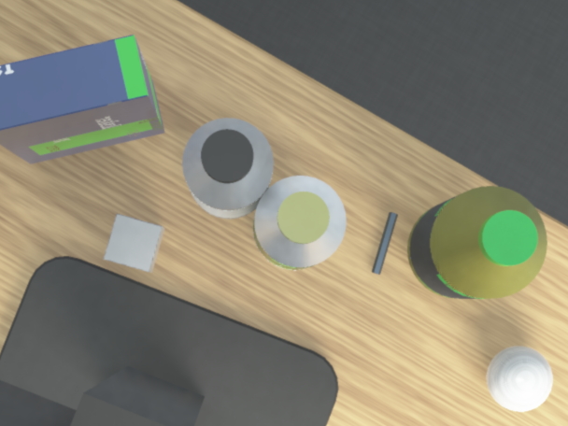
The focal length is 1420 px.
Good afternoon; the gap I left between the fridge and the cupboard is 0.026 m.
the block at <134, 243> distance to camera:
0.927 m
